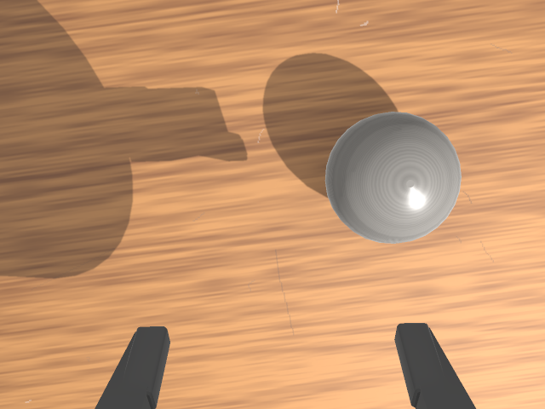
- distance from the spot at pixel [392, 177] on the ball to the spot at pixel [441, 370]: 53 mm
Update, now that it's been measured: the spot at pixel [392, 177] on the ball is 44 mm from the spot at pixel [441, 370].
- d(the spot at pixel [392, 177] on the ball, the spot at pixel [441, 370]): 44 mm
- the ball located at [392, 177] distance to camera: 110 mm
